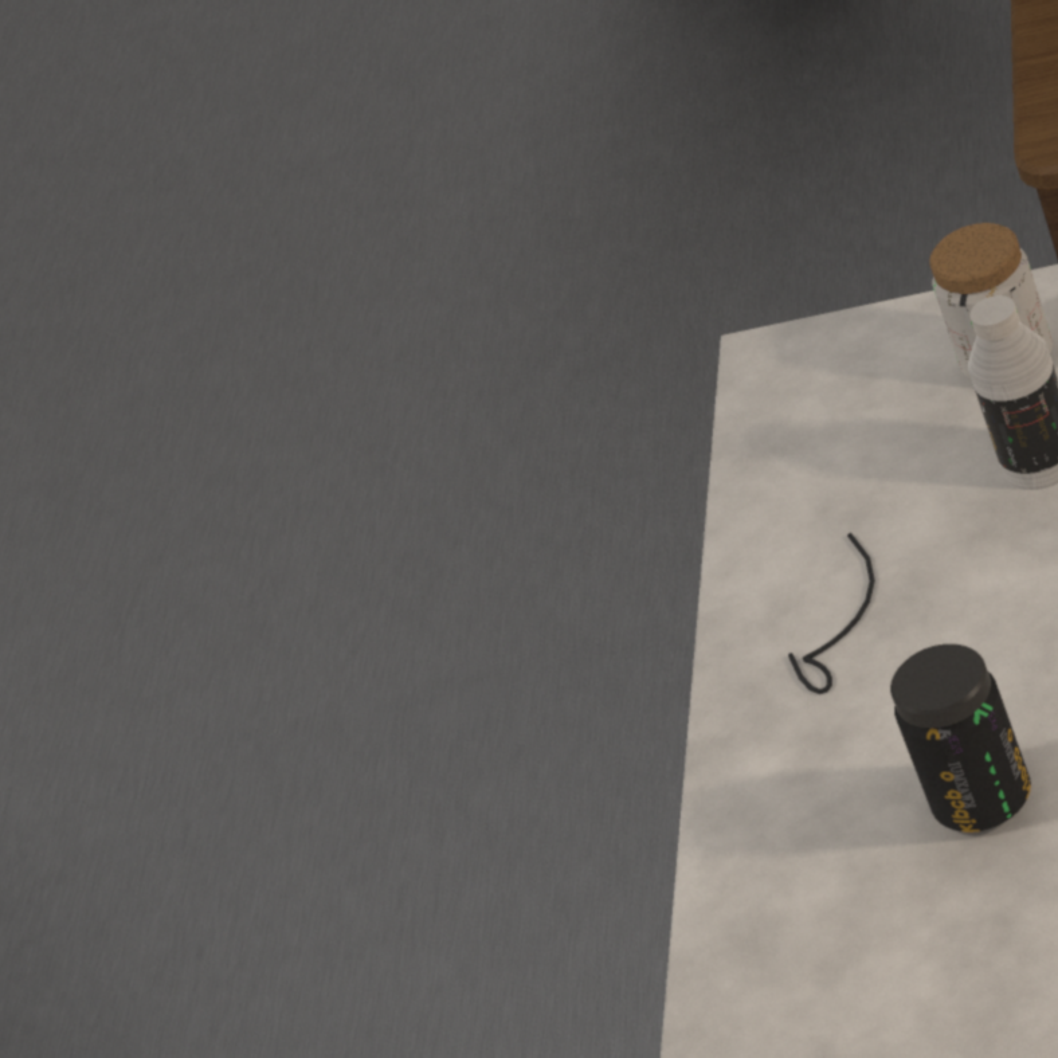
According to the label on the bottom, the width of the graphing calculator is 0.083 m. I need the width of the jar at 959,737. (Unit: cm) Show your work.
Depth ≈ 195.6 cm
Opposite edges: (910, 755), (1008, 720)
Apparent span = sqrt((1008 - 910)^2 + (755 - 720)^2) = 104 px
Focal length ≈ 3320 px
True span = depth * apparent span / focal length = 195.6 * 104 / 3320 = 6.1 cm
